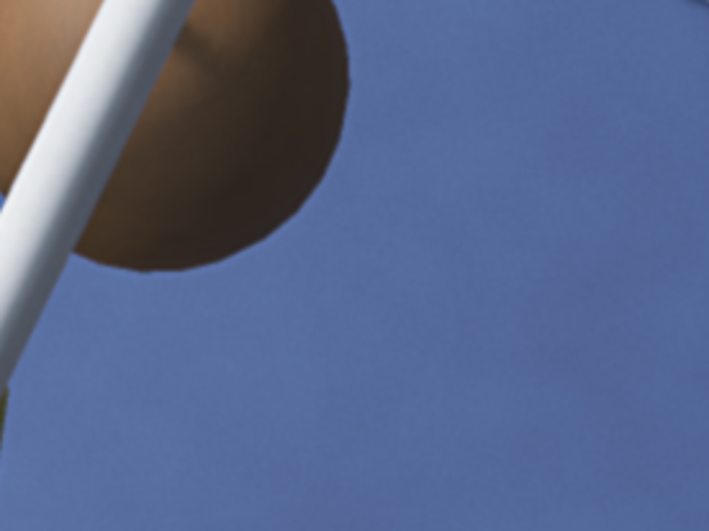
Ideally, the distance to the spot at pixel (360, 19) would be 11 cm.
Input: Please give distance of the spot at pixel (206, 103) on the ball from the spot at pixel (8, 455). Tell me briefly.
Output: 39.7 cm
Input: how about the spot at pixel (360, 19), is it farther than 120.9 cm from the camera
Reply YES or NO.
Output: YES
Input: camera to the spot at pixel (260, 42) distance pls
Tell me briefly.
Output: 106 cm or so.
